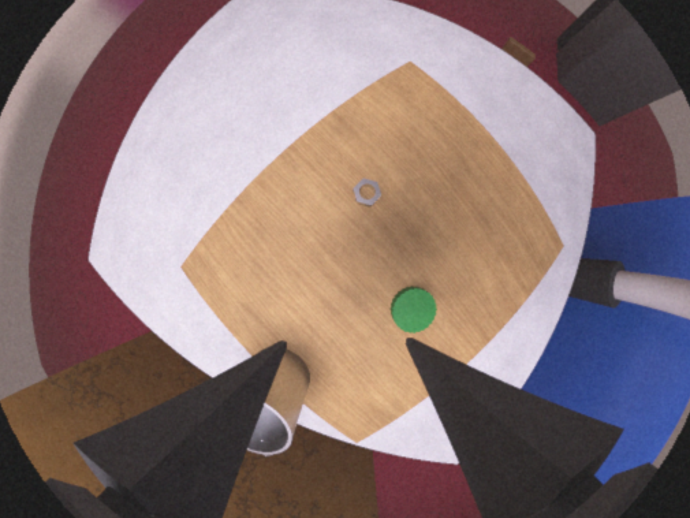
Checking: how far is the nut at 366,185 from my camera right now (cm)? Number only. 23.4
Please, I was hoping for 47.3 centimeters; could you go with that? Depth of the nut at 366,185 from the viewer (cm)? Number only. 23.4
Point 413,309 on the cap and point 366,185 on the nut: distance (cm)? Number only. 13.8
